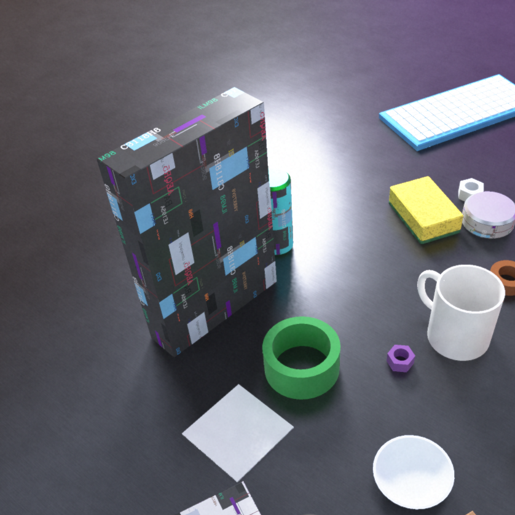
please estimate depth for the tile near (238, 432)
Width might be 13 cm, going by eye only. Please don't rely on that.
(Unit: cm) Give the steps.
Real size ≈ 9.8 cm
Edges: (209, 458), (264, 404)
Apparent size = √((264 - 209)² + (458 - 404)²) = 77 px
Focal length ≈ 650 px
Distance = focal length · real size / apparent size = 650 · 9.8 / 77 = 82.7 cm
